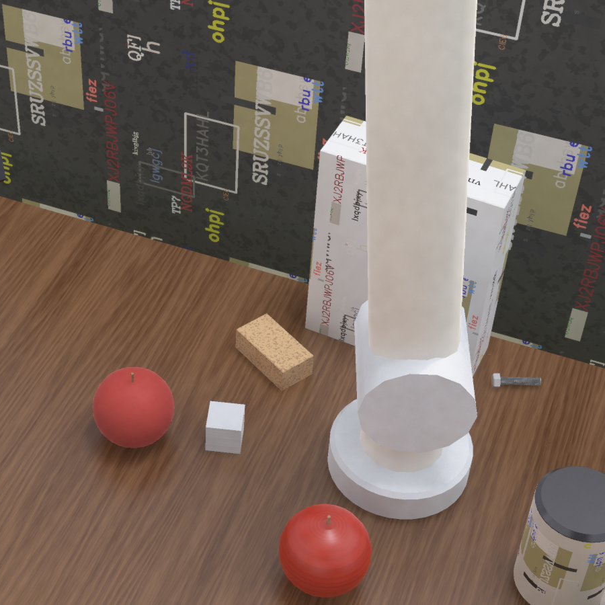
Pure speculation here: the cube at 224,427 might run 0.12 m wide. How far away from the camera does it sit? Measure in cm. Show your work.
Actual size: about 3.3 cm
Edge pixels: (206, 425), (243, 429)
Apparent size = sqrt((243 - 206)^2 + (429 - 425)^2) = 37 px
Focal length: about 1400 px
Distance = focal length * actual size / apparent size = 1400 * 3.3 / 37 = 124.9 cm
